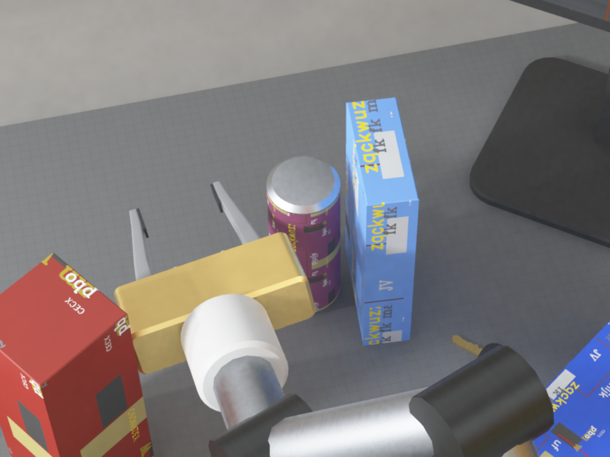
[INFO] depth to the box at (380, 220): 1102 millimeters
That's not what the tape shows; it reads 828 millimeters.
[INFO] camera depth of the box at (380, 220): 828 millimeters
